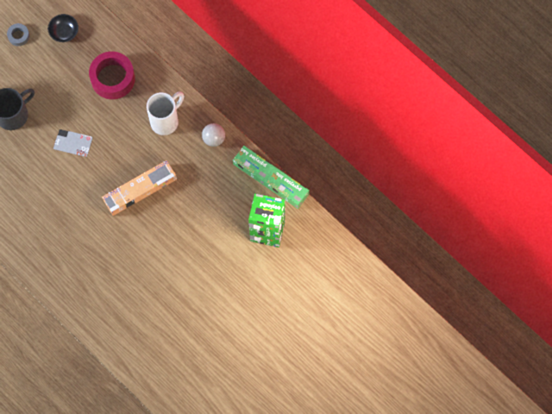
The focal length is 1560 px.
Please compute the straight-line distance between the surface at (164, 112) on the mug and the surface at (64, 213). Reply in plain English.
The distance is about 1.2 feet.
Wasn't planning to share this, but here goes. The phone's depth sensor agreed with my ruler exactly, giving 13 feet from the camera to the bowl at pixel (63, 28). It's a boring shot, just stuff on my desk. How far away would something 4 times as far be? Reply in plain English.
That comes to 52 feet.
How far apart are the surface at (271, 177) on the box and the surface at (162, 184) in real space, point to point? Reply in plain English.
I get 0.9 feet.
